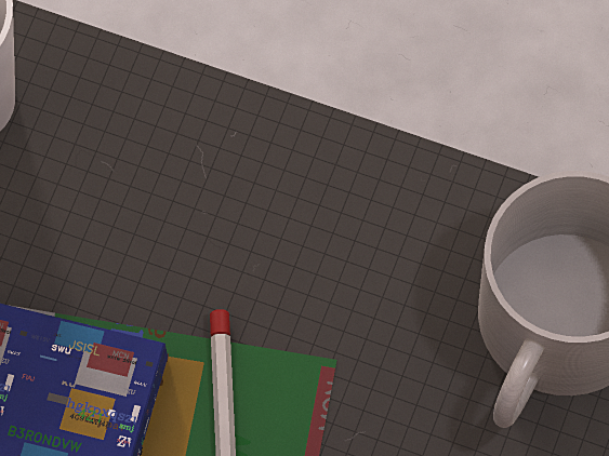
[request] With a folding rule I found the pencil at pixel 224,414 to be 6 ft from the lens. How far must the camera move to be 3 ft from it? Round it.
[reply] 3 ft
